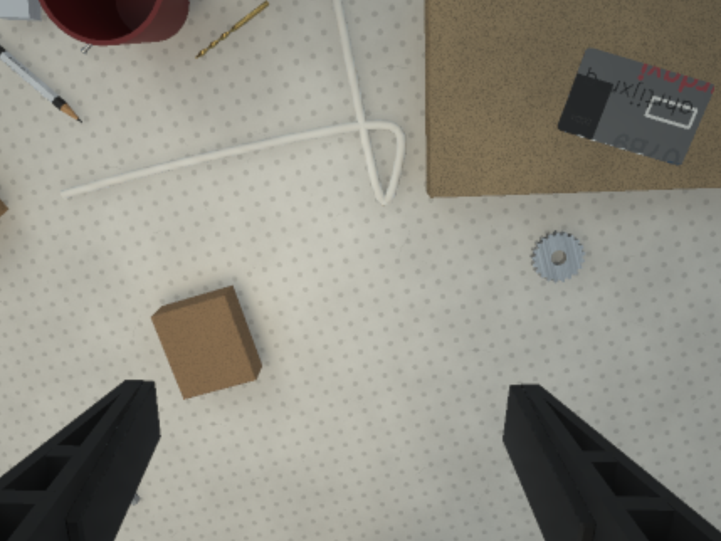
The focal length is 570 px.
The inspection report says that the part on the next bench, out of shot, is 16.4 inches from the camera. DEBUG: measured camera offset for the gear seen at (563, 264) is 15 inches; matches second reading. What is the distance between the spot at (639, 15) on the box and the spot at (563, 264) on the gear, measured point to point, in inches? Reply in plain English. I get 6 inches.
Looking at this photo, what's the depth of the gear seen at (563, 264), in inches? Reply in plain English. The depth is 15 inches.
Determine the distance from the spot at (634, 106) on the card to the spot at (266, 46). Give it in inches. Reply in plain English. Straight line: 8.8 inches.
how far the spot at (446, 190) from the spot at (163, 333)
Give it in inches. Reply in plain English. It comes to 8.2 inches.
